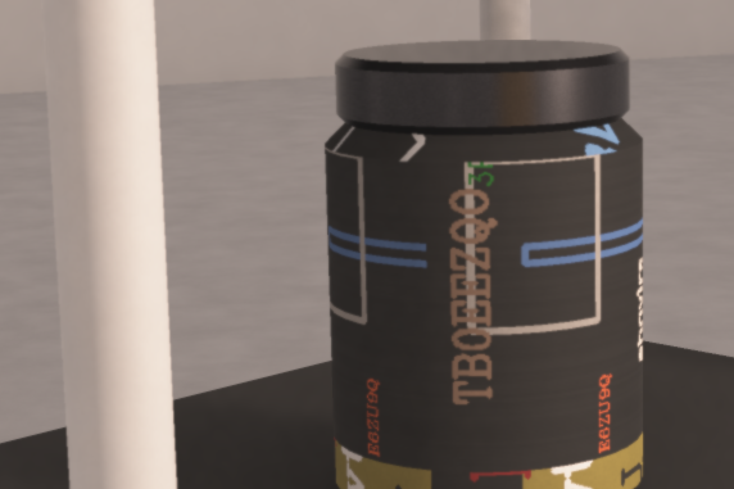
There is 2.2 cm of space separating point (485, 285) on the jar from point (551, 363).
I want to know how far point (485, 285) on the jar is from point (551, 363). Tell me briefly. I get 2.2 cm.
